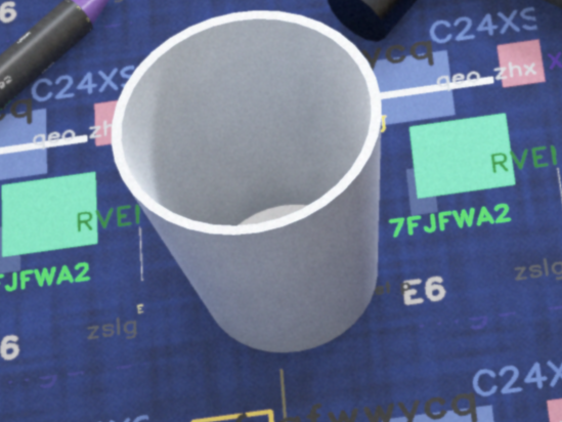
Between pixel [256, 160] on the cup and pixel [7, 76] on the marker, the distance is 4 inches.
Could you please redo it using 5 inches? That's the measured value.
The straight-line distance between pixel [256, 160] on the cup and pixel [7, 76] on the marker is 5 inches.
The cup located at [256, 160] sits 40 inches from the camera.
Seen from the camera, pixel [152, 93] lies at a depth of 38 inches.
